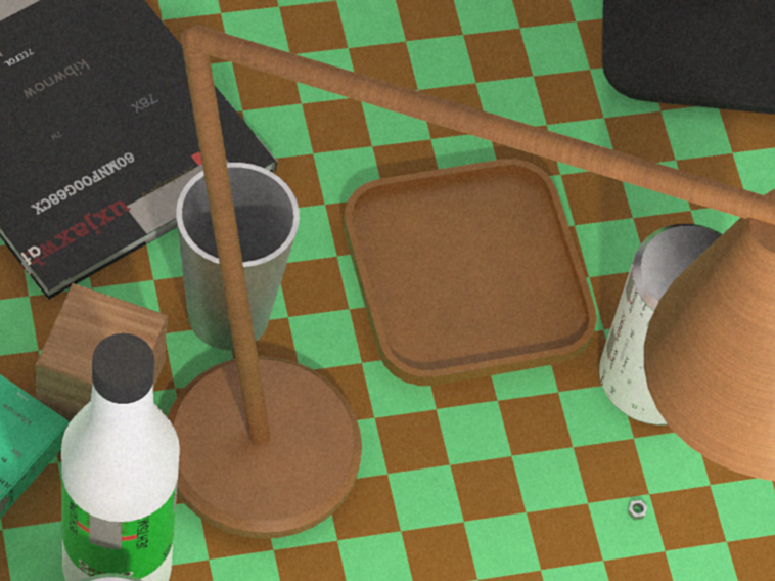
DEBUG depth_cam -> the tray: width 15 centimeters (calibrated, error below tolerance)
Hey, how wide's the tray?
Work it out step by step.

True size = 15.0 cm (given)
There's nothing to calculate: the width is 15.0 cm.
